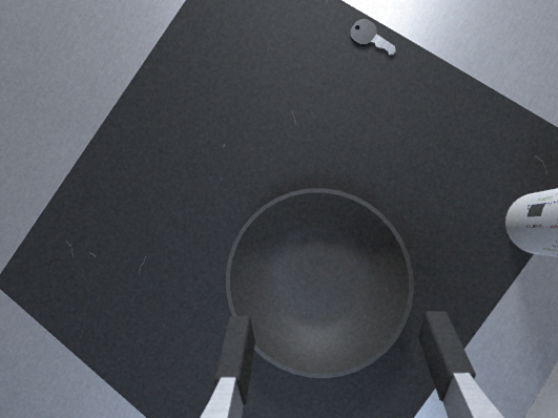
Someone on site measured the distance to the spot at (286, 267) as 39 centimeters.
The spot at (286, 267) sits 39 centimeters from the camera.
